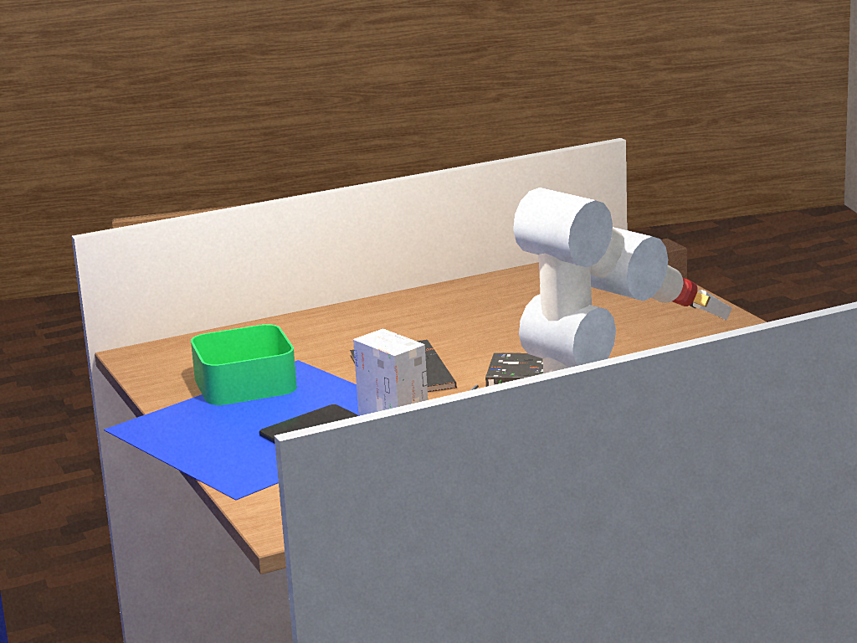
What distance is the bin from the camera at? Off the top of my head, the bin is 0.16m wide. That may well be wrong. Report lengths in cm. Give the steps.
True size ≈ 16.9 cm
Edges: (194, 372), (293, 356)
Apparent size = √((293 − 194)² + (372 − 356)²) = 100 px
Focal length ≈ 1820 px
Distance from the camera = focal length × true size / apparent size = 1820 × 16.9 / 100 = 307.6 cm
